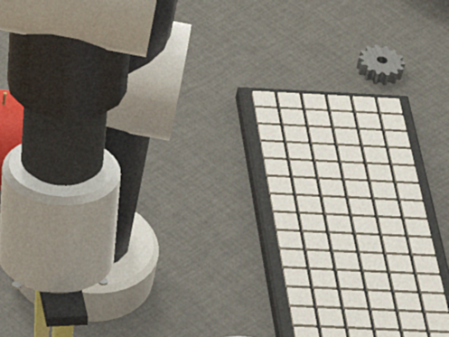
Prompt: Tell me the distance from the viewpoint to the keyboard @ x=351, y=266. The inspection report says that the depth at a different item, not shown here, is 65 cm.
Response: 197 cm

